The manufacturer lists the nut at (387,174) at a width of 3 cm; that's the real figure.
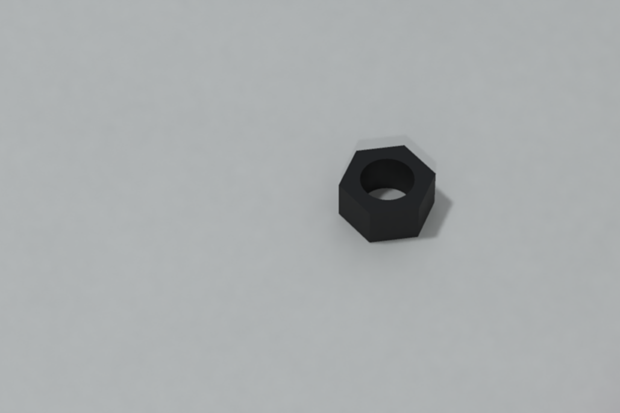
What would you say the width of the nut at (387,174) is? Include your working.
Real size = 3.0 cm (your figure)
There's nothing to calculate: the width is 3.0 cm.
